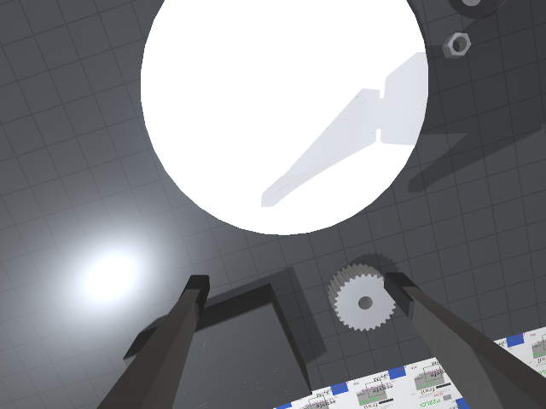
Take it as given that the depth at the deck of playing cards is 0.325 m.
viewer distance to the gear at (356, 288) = 0.206 m
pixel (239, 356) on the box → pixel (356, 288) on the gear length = 0.091 m
